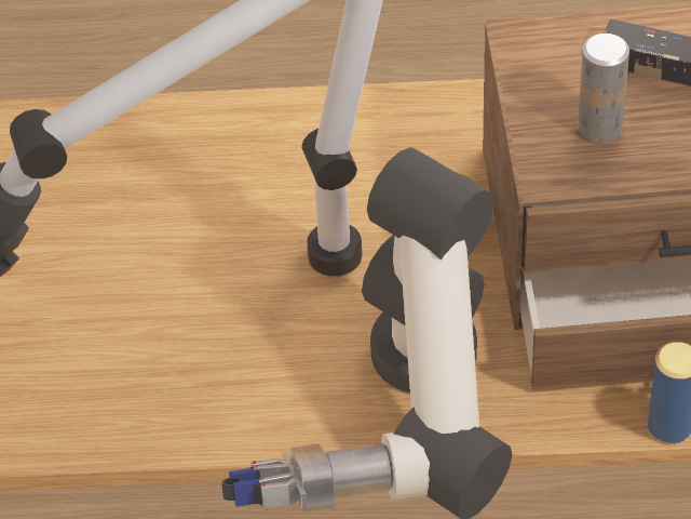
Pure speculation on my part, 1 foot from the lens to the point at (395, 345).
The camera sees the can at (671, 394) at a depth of 8 feet.
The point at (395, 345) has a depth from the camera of 9 feet.
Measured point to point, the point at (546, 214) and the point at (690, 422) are 1 foot apart.
